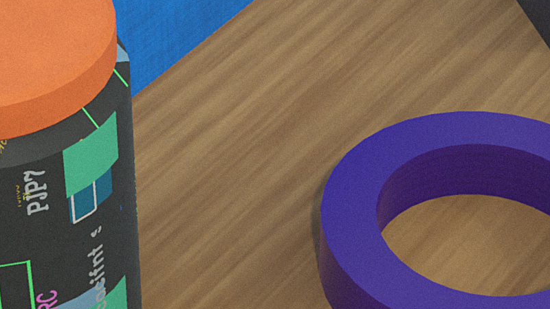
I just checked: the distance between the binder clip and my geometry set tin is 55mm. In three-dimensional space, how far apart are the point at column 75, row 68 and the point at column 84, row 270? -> 68mm
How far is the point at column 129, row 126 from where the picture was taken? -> 469mm
